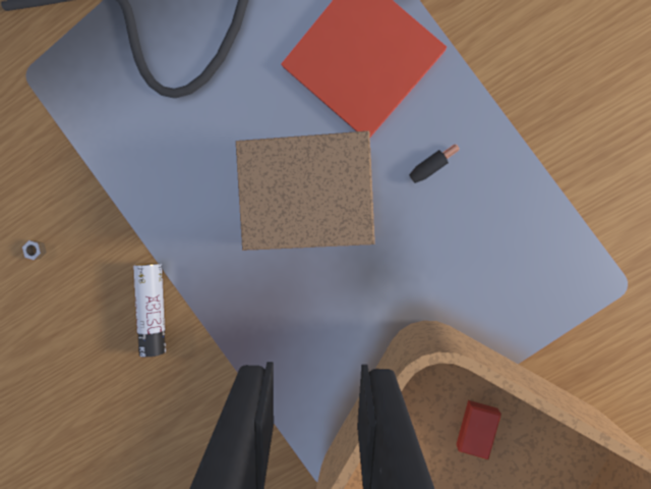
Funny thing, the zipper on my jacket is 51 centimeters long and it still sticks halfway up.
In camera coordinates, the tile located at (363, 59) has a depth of 30 centimeters.
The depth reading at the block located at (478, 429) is 30 centimeters.
